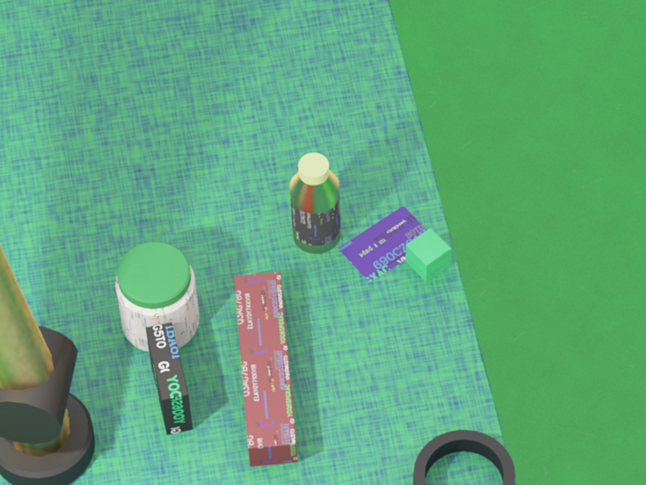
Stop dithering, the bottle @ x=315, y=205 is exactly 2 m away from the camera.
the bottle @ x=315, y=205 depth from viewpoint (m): 2
